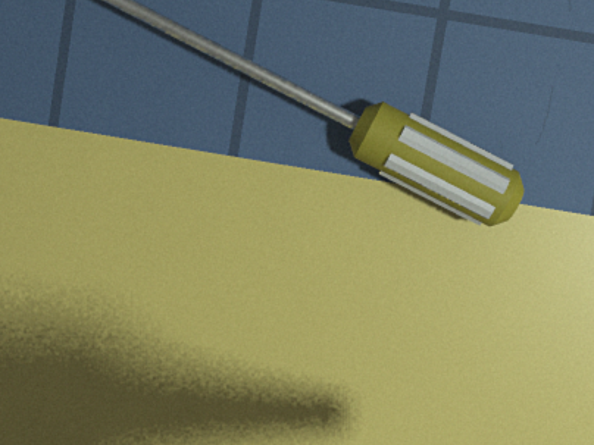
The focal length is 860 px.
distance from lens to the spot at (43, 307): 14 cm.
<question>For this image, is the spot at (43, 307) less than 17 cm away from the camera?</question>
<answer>yes</answer>
